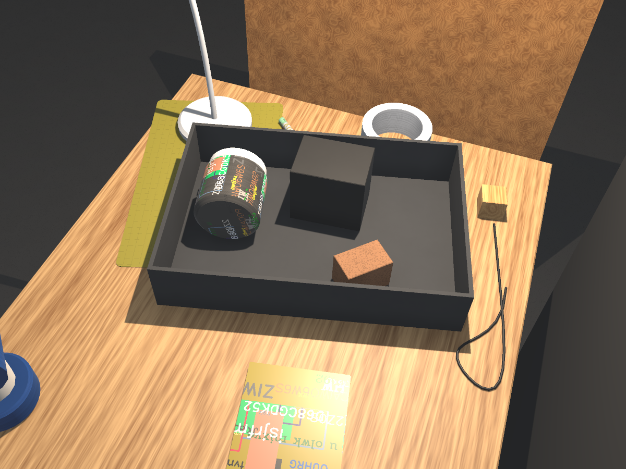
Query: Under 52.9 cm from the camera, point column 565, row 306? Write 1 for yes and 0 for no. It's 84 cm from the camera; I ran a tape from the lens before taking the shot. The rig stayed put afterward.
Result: 0.
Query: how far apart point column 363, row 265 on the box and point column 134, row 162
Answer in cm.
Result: Approximately 31.4 cm.
